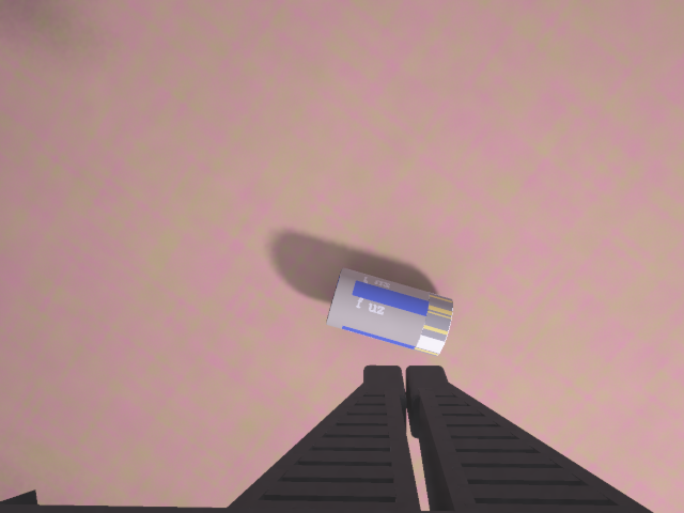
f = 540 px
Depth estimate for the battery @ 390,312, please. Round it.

Approx. 0.22 meters

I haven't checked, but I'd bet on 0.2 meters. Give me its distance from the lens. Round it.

Approx. 0.22 meters

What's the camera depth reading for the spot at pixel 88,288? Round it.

Approx. 0.26 meters

